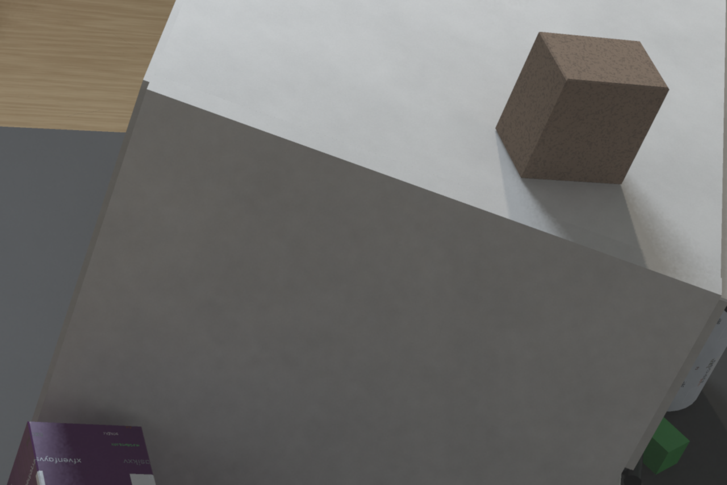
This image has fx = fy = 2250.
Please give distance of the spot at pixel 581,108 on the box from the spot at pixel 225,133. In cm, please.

About 18.1 cm

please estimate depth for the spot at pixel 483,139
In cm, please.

About 118 cm

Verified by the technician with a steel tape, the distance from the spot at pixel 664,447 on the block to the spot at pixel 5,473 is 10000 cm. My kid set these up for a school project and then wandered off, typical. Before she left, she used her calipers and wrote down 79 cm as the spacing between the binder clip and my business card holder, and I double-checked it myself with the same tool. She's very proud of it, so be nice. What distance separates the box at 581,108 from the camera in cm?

About 114.2 cm

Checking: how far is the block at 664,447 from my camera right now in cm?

About 150.1 cm

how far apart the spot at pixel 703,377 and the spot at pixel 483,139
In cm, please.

About 43.4 cm

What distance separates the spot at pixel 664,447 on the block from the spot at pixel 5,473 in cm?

About 44.9 cm, going by the photo. Is 10000 cm a typo?

